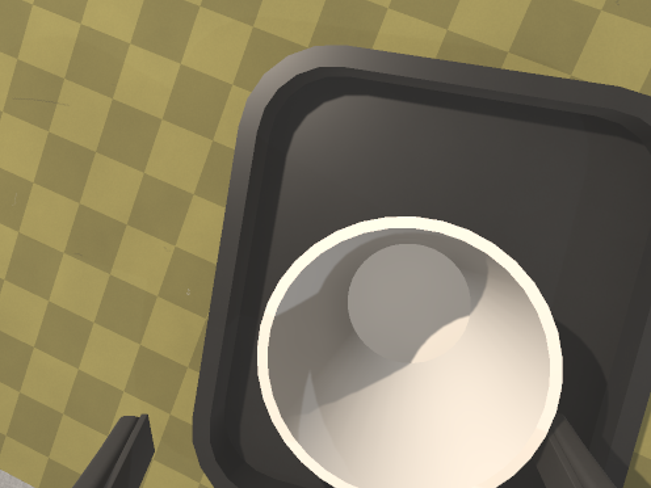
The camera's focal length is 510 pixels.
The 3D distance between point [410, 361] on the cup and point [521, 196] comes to 3.2 in.
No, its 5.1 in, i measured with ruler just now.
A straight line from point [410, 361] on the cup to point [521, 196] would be 5.1 in long.
